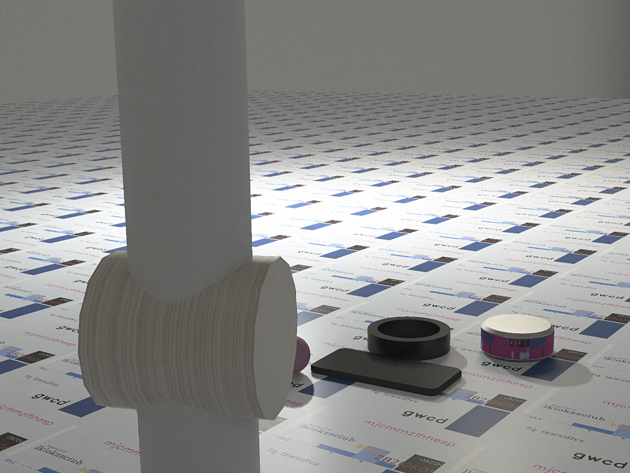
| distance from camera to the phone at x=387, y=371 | 104.4 cm |
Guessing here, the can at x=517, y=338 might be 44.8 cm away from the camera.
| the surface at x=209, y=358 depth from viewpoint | 59.1 cm |
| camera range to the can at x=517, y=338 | 108.1 cm |
